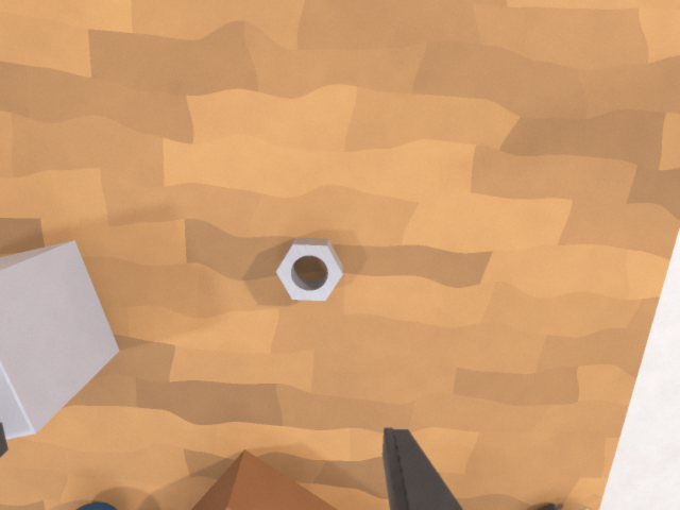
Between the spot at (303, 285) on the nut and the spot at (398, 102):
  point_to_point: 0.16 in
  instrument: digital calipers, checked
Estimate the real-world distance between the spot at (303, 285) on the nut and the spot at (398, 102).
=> About 4.5 in, going by the photo. Is 0.16 in a typo?
